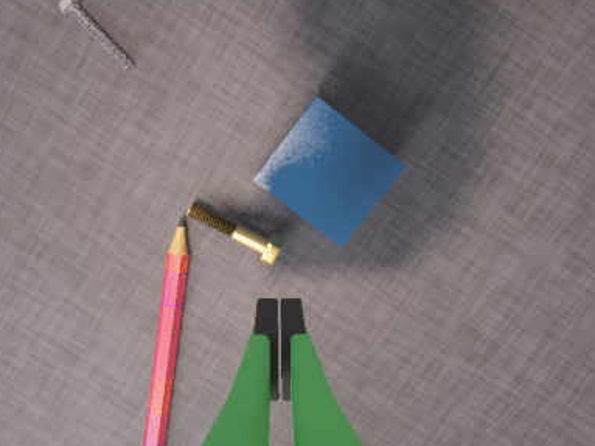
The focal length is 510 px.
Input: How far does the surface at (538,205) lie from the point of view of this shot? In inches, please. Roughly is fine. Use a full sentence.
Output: Measured from the camera, the surface at (538,205) is 9 in away.
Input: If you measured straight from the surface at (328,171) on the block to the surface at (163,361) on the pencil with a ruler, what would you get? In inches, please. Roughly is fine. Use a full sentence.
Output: A straight line from the surface at (328,171) on the block to the surface at (163,361) on the pencil would be 4 in long.
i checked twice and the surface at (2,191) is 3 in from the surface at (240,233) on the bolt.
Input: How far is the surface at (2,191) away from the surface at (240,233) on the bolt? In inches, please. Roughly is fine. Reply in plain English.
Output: Straight-line distance, the surface at (240,233) on the bolt to the surface at (2,191): 3 in.
